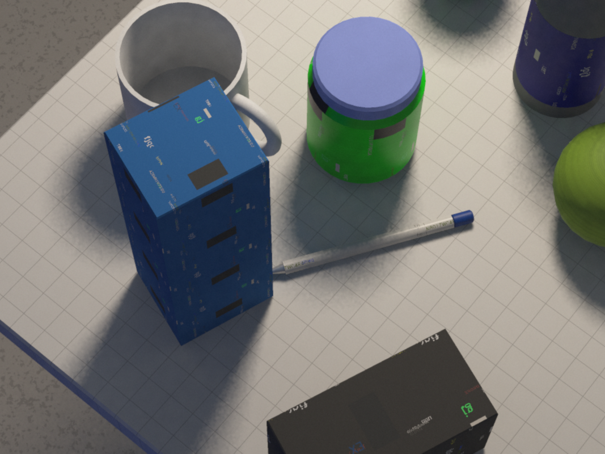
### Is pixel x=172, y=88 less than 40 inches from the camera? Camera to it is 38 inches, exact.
yes

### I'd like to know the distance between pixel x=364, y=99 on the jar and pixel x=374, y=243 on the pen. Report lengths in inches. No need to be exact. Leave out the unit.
4

